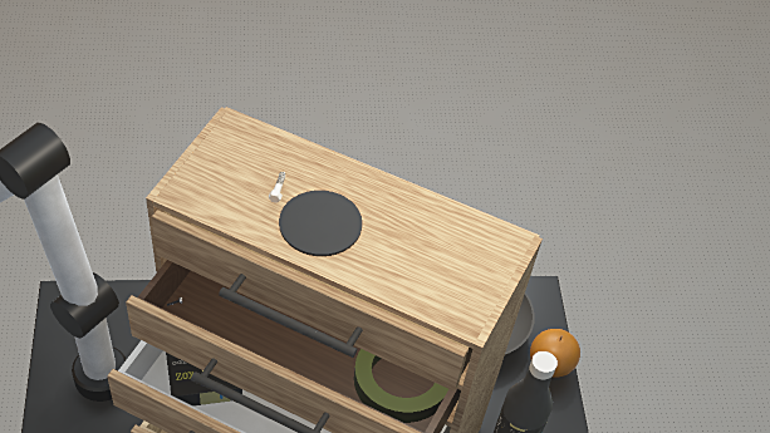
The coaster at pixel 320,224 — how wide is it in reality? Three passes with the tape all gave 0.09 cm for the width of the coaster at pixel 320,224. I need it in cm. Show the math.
0.09 cm can't be right, so I'll go by the picture.
Depth: about 120.2 cm
Edge pixels: (279, 218), (361, 228)
Size in the image = sqrt((361 - 279)^2 + (228 - 218)^2) = 83 px
Focal length: about 1100 px
True size = depth * size in the image / focal length = 120.2 * 83 / 1100 = 9.1 cm
